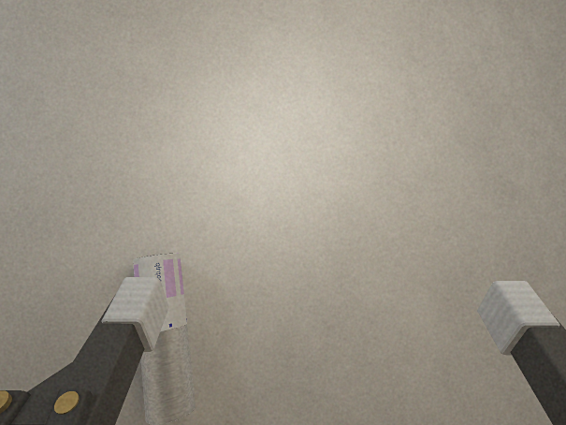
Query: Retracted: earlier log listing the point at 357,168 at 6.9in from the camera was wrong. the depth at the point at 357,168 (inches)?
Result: 9.1
